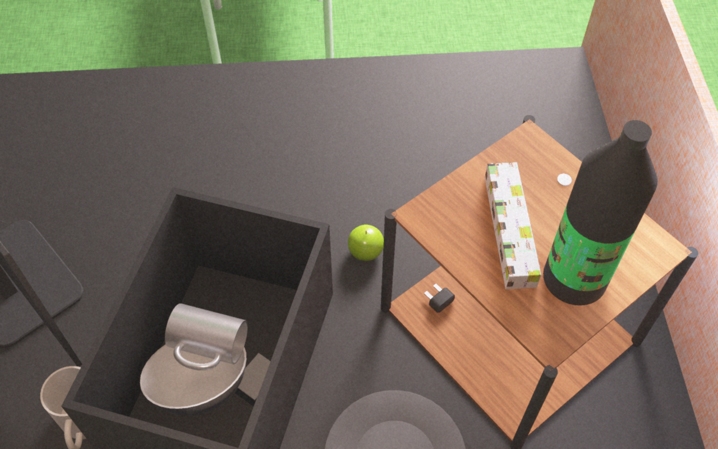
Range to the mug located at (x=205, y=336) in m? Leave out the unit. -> 1.252
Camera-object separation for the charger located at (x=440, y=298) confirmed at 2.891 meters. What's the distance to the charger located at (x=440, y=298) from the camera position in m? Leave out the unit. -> 2.891
